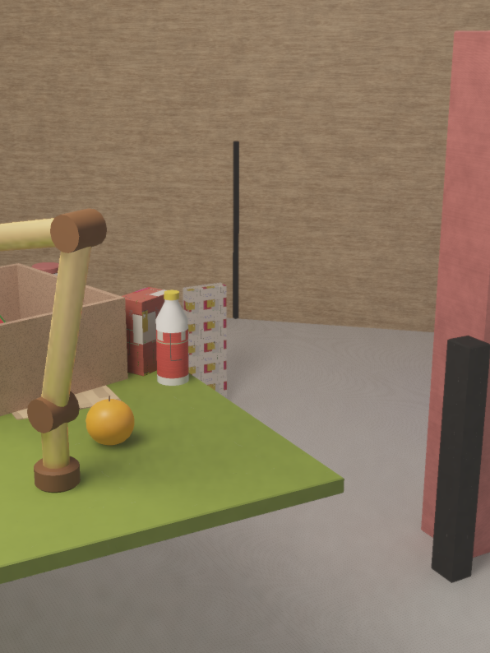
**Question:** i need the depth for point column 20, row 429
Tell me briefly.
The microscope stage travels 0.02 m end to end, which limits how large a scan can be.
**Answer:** The camera is 1.67 m from point column 20, row 429.

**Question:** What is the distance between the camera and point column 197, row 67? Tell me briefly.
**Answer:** Roughly 4.96 m.

